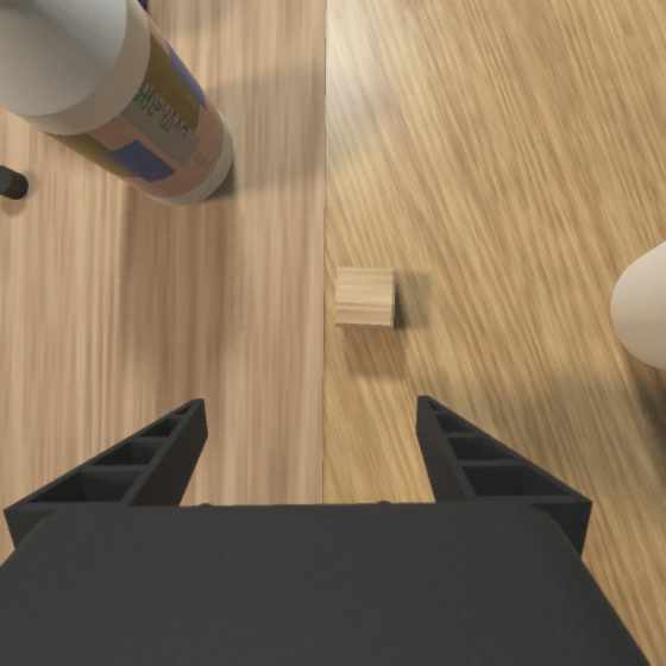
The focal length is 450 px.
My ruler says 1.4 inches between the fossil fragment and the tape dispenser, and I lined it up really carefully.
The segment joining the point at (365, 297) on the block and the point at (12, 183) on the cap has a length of 8.7 inches.
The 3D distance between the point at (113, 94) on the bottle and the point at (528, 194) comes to 7.8 inches.
